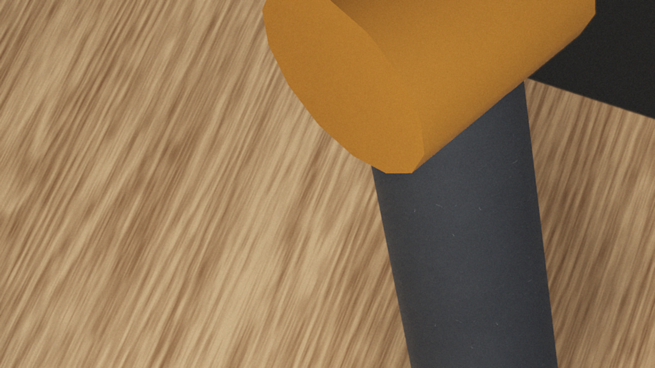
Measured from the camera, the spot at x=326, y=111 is 90 centimeters away.
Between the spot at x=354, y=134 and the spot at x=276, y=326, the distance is 46 centimeters.
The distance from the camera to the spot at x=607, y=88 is 255 centimeters.
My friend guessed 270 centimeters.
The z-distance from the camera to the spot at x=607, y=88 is 255 centimeters.
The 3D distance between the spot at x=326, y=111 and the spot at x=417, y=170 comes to 5 centimeters.
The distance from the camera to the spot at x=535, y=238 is 97 centimeters.
